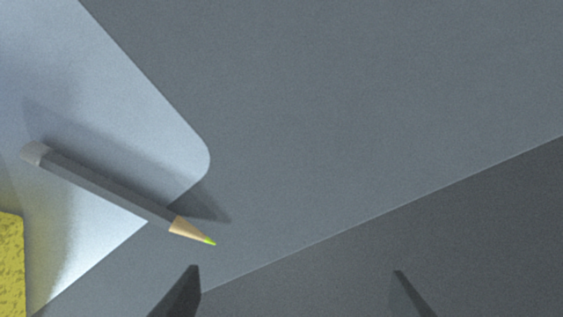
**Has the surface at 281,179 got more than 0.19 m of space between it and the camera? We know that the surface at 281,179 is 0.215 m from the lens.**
Yes

